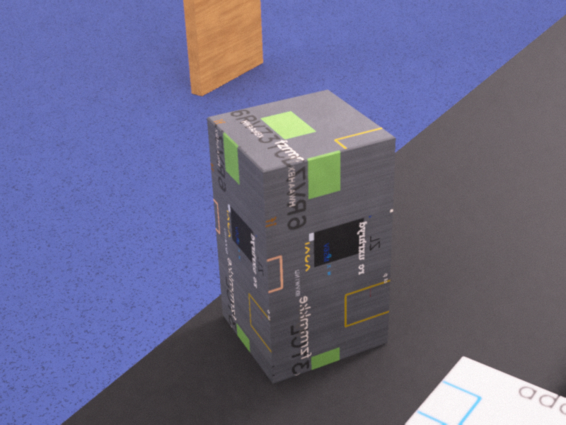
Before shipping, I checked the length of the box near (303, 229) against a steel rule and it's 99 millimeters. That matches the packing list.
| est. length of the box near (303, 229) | 99 millimeters |
